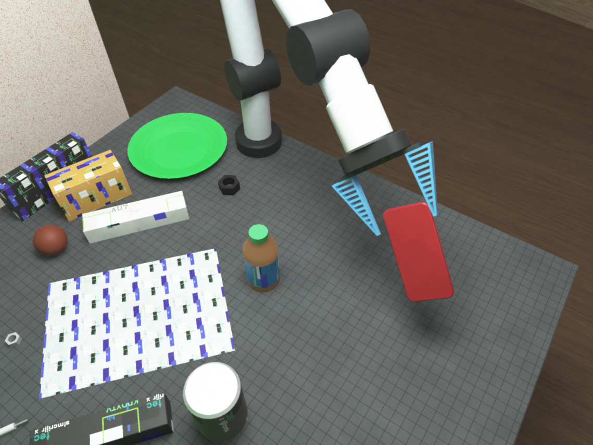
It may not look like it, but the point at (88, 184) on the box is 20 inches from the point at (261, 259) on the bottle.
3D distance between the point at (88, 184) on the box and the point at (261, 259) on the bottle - 20 inches
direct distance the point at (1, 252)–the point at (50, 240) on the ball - 6 inches
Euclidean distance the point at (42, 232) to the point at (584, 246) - 87 inches
